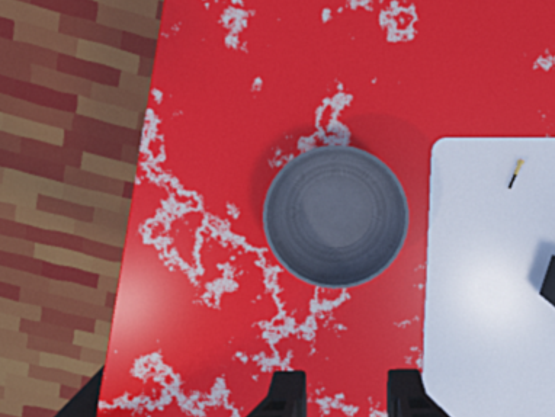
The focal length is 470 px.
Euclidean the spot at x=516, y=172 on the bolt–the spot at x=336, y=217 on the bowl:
16.2 cm
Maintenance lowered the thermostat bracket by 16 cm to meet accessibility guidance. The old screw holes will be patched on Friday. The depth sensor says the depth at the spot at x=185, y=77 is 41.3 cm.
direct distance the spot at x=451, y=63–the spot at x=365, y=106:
8 cm
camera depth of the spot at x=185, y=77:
41.3 cm
